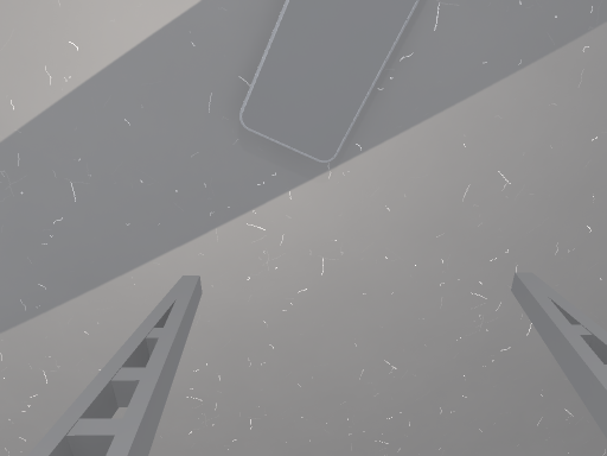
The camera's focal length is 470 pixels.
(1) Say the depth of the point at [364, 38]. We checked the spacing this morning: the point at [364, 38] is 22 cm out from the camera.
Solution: Using the given value, 22 cm.
